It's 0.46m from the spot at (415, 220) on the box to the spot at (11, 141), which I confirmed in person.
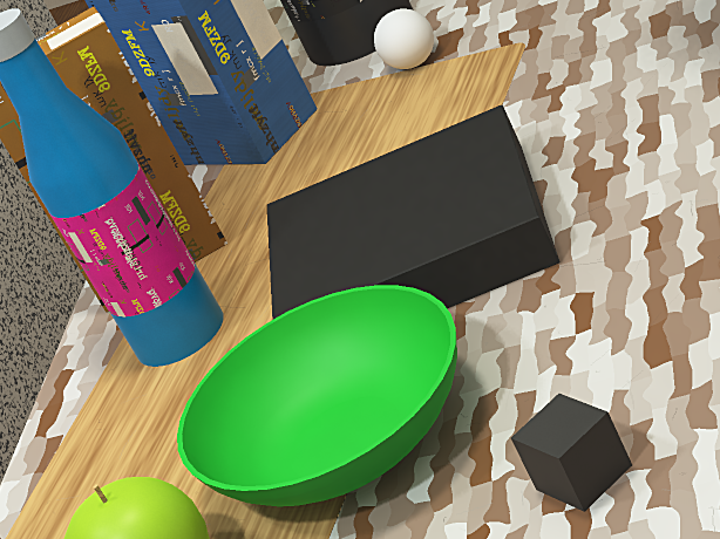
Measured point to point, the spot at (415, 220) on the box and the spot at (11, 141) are 0.46m apart.
